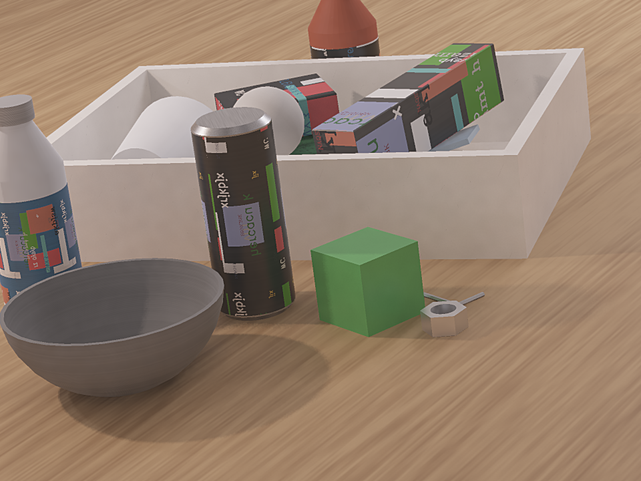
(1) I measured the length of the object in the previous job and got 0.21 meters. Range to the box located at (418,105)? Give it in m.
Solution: 1.46
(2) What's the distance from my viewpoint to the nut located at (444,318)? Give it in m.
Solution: 1.25
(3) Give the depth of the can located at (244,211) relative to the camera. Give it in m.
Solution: 1.29
